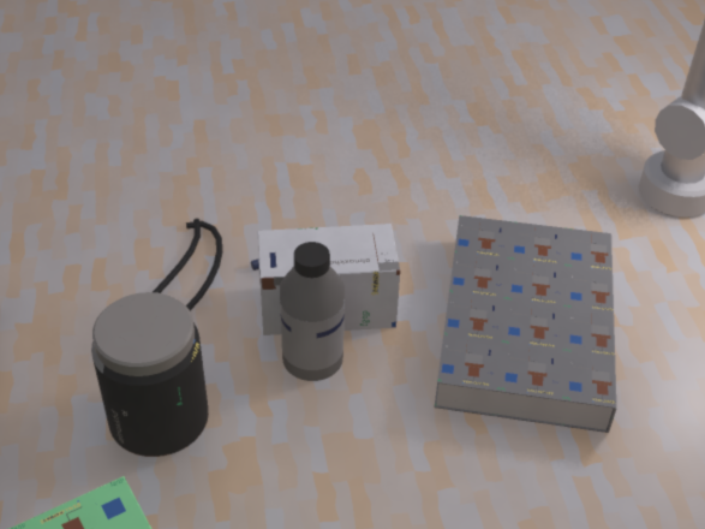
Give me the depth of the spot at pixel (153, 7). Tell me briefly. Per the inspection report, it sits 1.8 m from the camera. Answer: The depth is 1.8 m.
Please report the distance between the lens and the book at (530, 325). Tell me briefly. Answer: That's 1.21 m.
